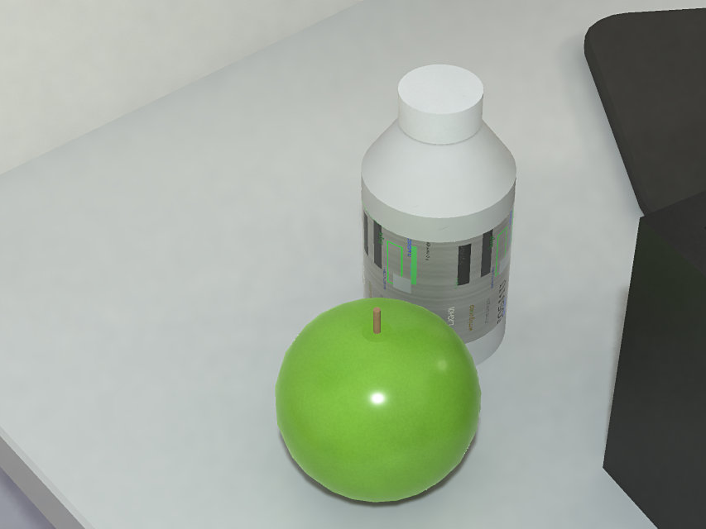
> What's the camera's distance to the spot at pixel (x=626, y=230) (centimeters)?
About 62.7 cm.
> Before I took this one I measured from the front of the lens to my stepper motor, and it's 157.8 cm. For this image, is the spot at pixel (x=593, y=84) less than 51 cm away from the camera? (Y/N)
N.
